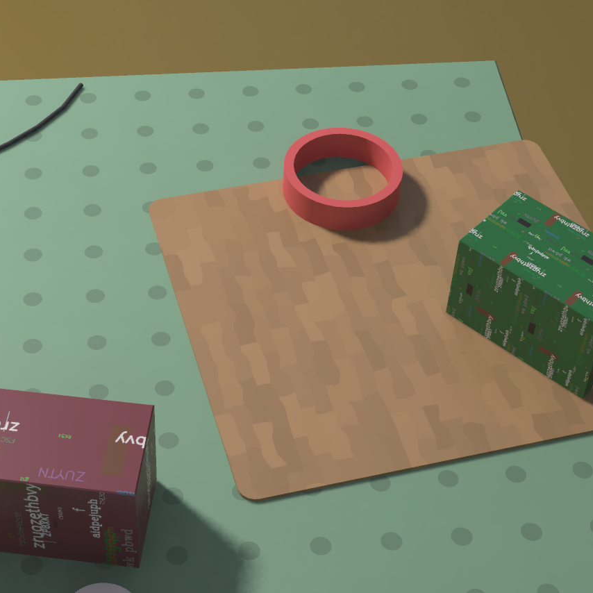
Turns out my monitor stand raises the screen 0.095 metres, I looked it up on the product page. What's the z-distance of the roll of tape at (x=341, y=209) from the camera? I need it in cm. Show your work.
True span ~ 9.0 cm
Endpoints: (282, 179), (401, 179)
Span in the image = 401 - 282 = 119 px
Focal length ~ 1460 px
Distance = focal length * true span / span in the image = 1460 * 9.0 / 119 = 110.4 cm
